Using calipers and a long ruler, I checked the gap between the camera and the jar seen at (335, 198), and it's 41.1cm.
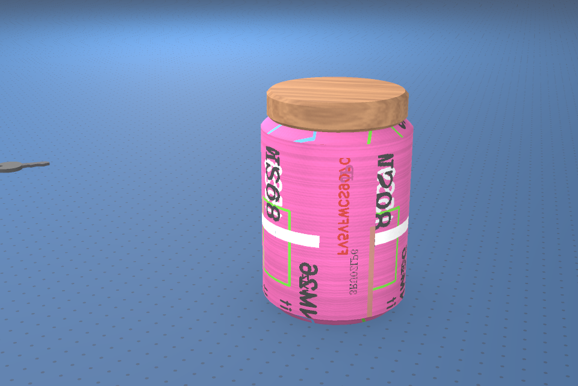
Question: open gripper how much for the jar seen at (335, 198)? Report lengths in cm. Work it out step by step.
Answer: Depth = 41.1 cm (your figure)
Edge pixels: (262, 200), (409, 200)
Apparent span = 409 - 262 = 147 px
Focal length ≈ 770 px
Actual span = depth × apparent span / focal length = 41.1 × 147 / 770 = 7.8 cm
